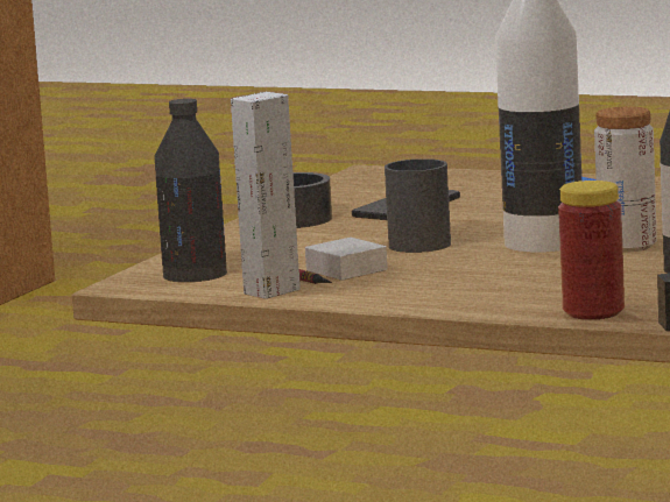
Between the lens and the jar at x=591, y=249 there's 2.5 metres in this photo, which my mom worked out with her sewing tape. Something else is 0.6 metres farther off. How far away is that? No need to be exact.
3.1 metres
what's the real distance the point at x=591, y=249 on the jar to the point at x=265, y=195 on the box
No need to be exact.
0.4 metres
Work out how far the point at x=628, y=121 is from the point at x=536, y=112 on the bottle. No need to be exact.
0.1 metres
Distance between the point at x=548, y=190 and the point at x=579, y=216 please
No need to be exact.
0.3 metres
